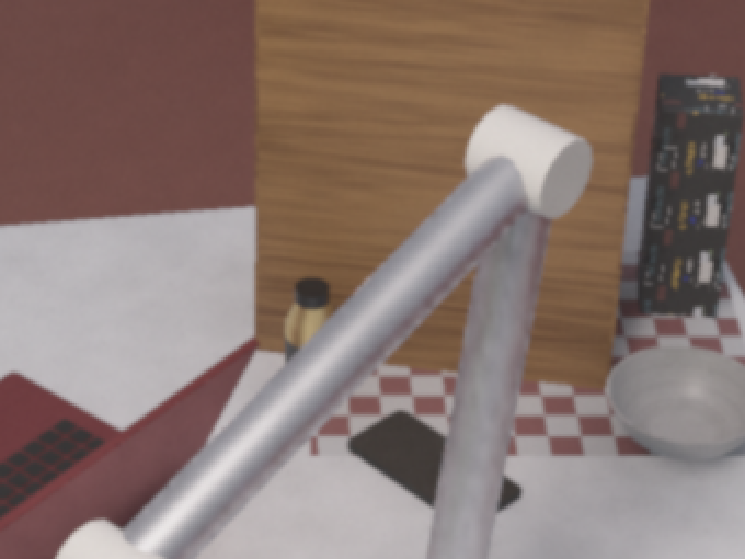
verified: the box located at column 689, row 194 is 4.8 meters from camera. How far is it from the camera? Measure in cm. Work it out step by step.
Depth = 480.0 cm, as given
There's nothing to calculate: the depth is 480.0 cm.
